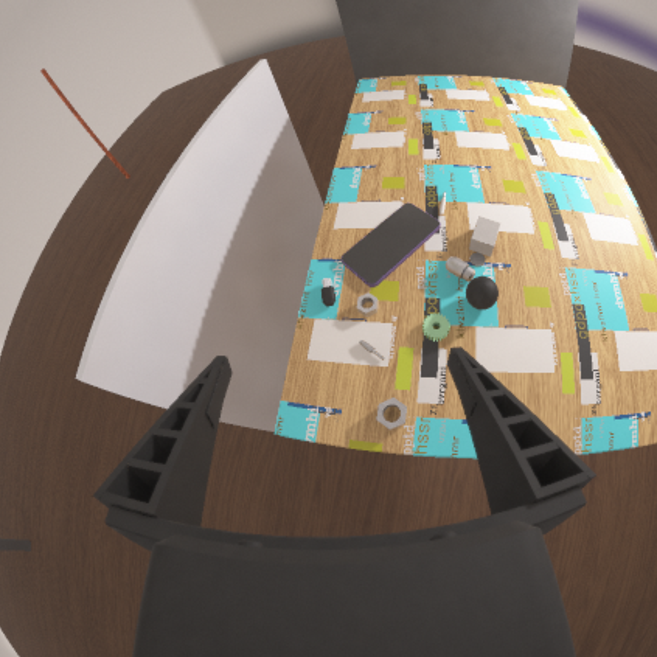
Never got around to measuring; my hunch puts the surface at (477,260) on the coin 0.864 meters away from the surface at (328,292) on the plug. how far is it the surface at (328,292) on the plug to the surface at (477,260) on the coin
0.215 meters
